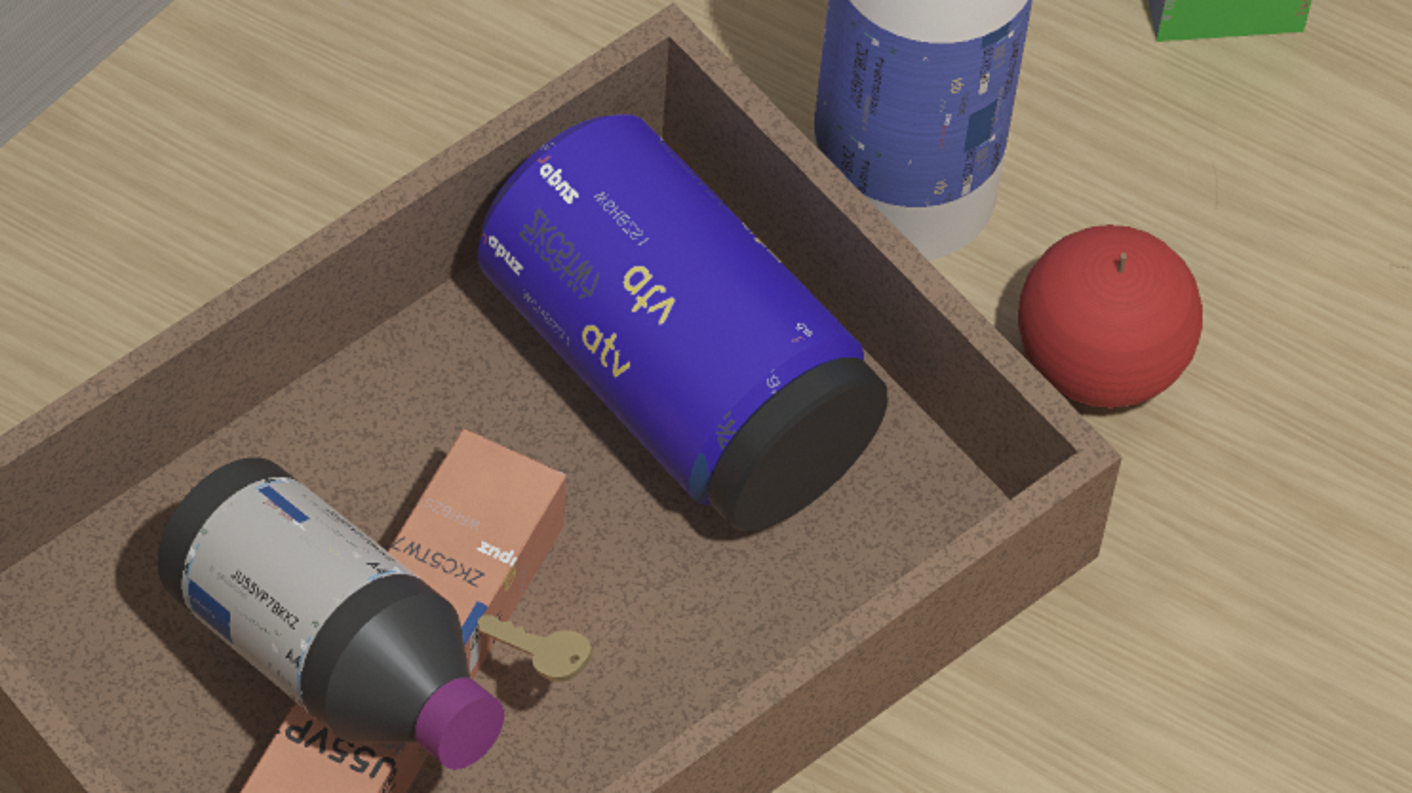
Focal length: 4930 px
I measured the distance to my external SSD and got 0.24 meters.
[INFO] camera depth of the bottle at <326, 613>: 1.74 meters.
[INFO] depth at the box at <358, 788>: 1.77 meters.
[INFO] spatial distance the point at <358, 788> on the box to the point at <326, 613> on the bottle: 0.07 meters.
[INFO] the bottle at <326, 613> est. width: 0.06 meters.
